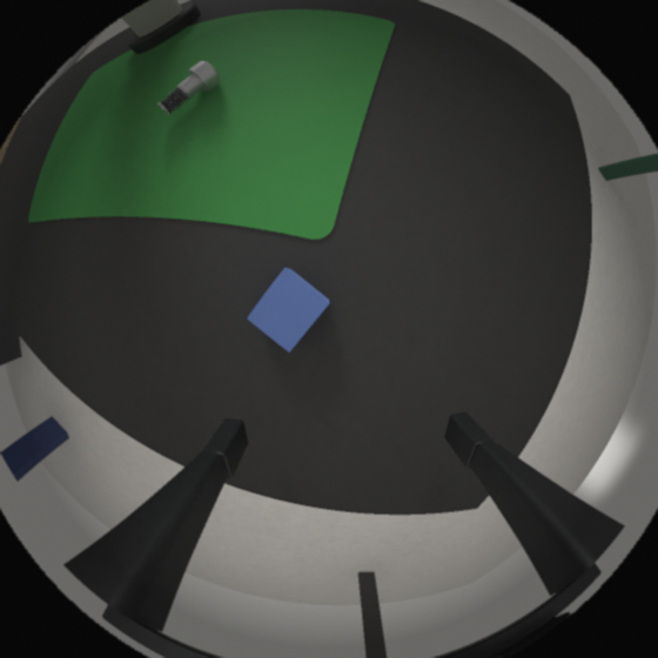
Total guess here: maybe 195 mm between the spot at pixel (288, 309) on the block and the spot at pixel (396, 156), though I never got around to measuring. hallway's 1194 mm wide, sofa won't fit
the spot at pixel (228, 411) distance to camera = 132 mm
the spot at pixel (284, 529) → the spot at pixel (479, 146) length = 1786 mm
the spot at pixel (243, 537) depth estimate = 1150 mm
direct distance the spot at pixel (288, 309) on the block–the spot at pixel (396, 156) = 104 mm
